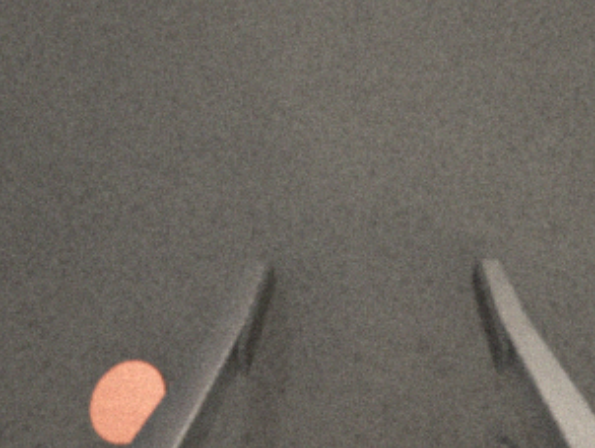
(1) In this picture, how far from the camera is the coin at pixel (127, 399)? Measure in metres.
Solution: 0.175m
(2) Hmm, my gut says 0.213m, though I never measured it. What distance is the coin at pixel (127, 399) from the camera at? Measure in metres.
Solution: 0.175m
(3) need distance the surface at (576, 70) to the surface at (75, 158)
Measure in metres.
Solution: 0.208m
